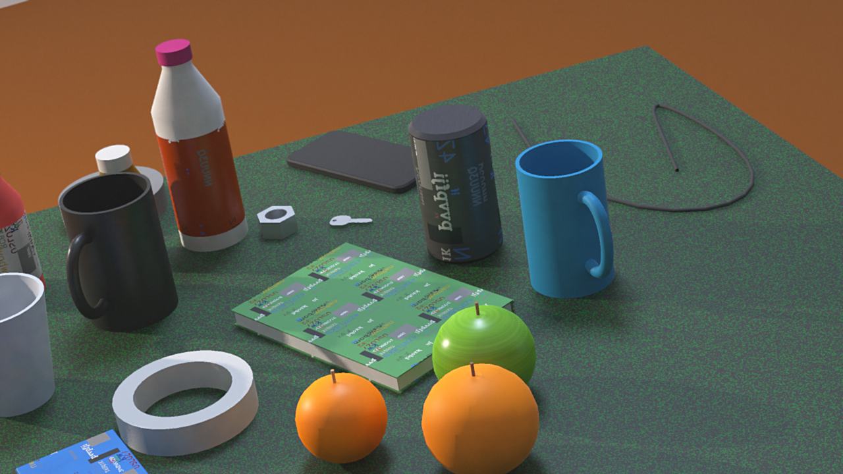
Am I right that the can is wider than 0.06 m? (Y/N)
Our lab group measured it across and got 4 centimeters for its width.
N.
